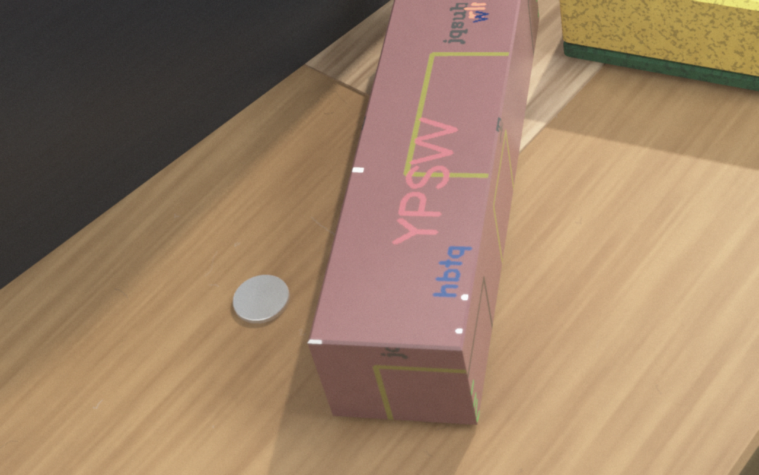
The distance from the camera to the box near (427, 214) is 40.7 cm.
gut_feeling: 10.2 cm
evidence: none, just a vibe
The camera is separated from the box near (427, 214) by 40.7 cm.
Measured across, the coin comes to 1.8 cm.
